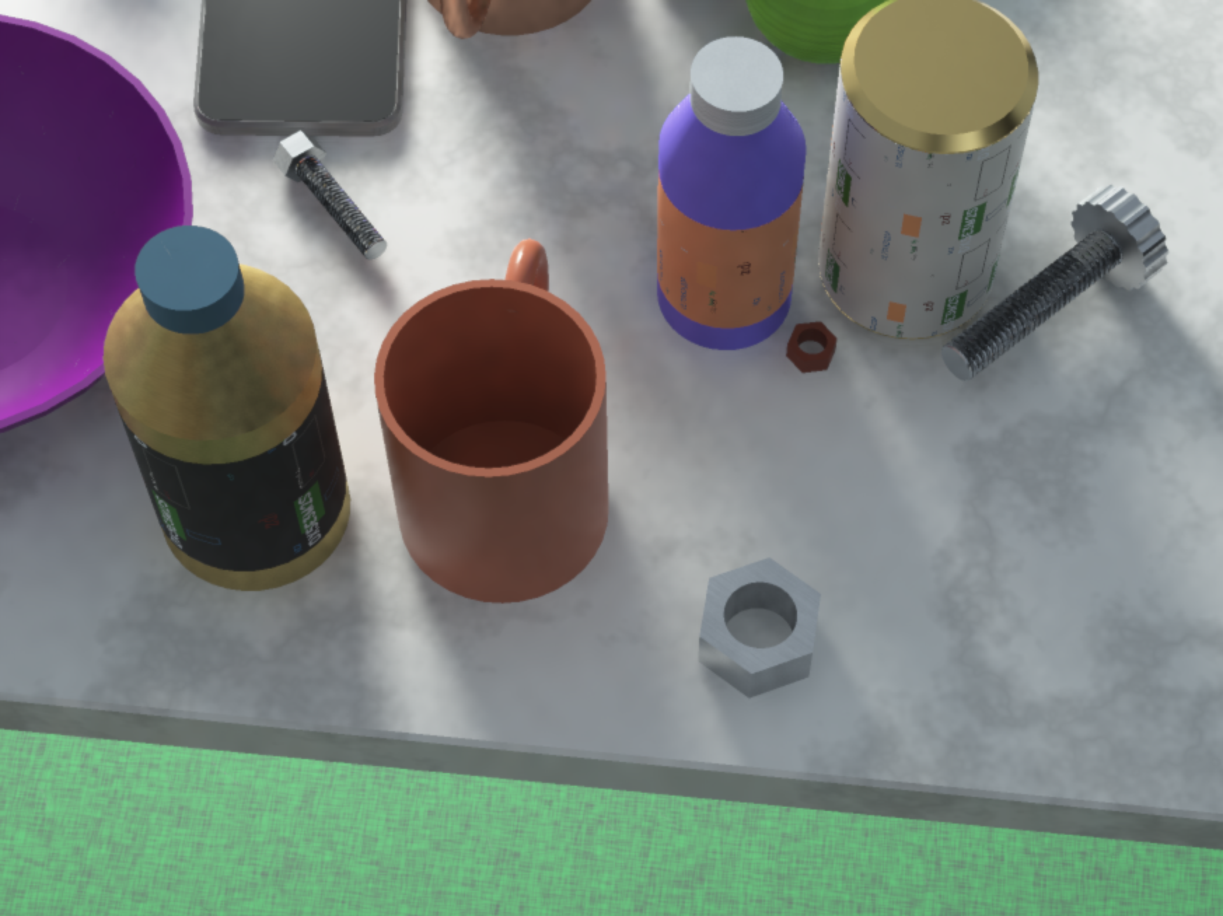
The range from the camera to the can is 82 cm.
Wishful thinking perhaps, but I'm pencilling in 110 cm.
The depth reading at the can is 82 cm.
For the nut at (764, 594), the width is 4 cm.
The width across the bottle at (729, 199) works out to 5 cm.
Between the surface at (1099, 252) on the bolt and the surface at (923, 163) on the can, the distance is 12 cm.
